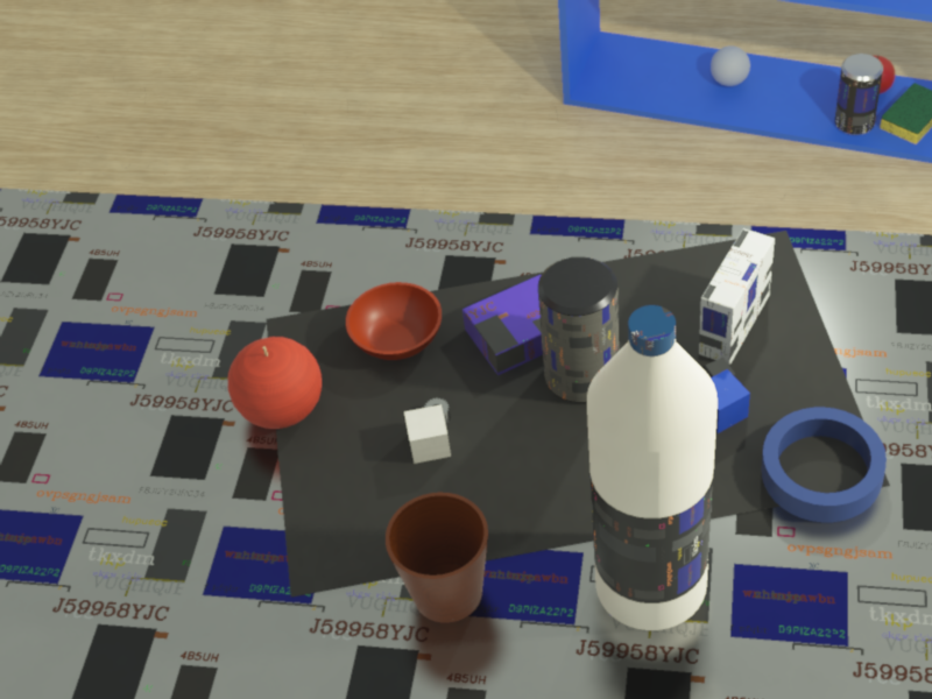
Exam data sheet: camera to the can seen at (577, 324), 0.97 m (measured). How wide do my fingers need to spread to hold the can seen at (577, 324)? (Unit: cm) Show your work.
Depth ≈ 97.0 cm (as stated)
Opposite edges: (541, 331), (617, 327)
Size in pixels = √((617 − 541)² + (331 − 327)²) = 76 px
Focal length ≈ 1510 px
Real size = depth × size in pixels / focal length = 97.0 × 76 / 1510 = 4.9 cm
